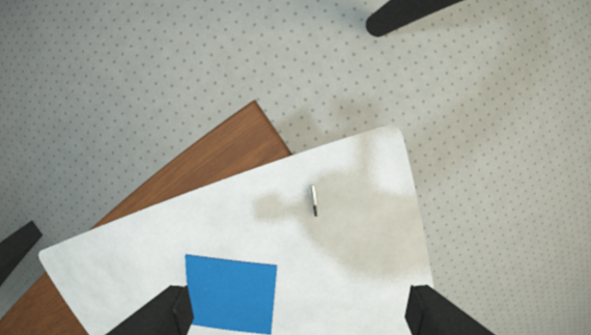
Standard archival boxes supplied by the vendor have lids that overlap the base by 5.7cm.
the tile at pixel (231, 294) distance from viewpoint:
36.1cm
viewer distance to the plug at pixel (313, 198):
32.7cm
